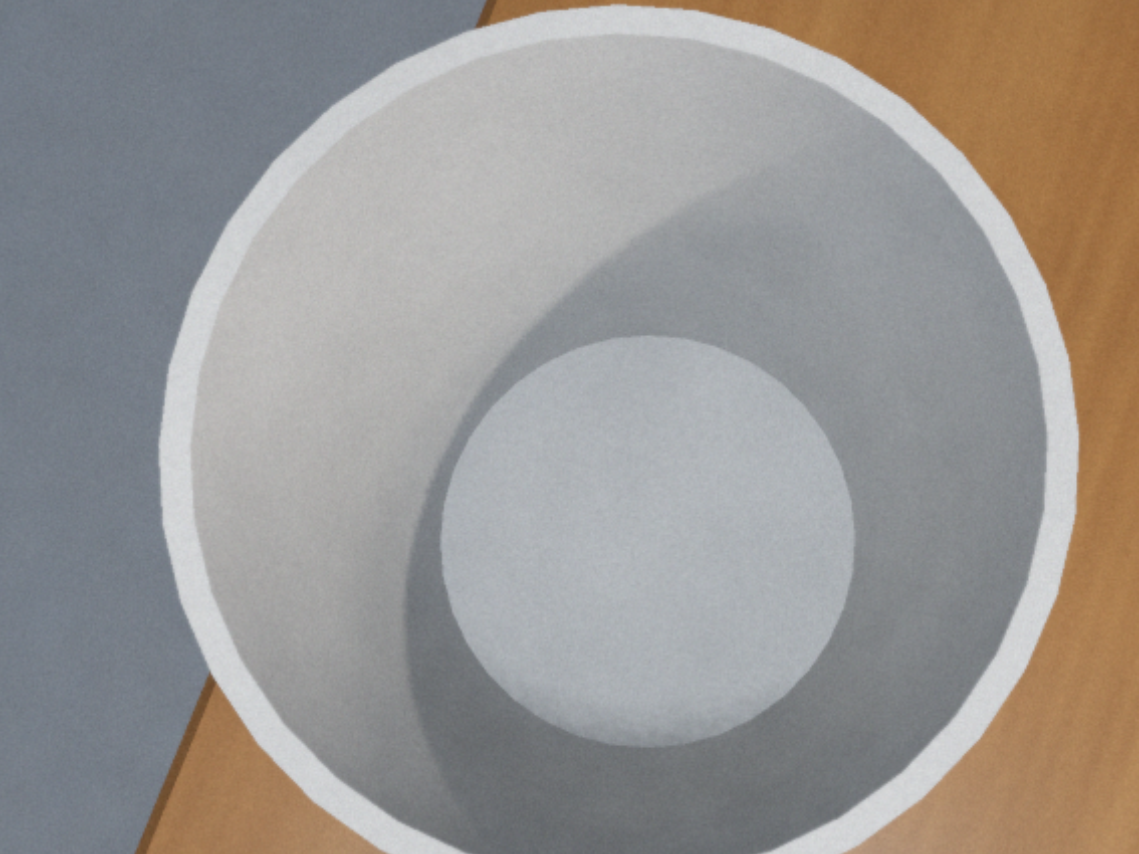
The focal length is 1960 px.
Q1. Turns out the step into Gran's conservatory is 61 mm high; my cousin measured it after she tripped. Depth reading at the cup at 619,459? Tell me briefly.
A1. 268 mm from the camera.

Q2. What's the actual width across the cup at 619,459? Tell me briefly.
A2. 89 mm or so.

